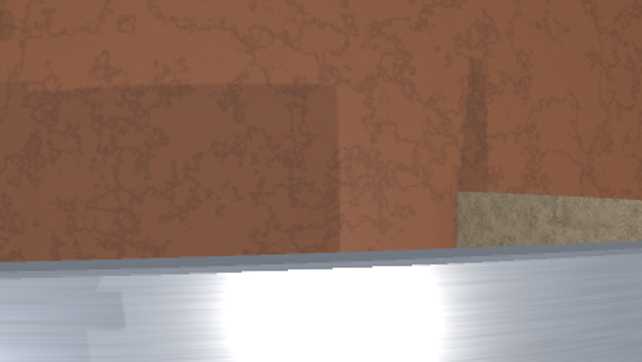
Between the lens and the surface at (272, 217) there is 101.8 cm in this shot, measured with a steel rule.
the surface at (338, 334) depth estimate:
18.8 cm.
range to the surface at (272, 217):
101.8 cm.
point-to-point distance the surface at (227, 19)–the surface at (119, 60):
21.1 cm.
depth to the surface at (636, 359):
22.2 cm.
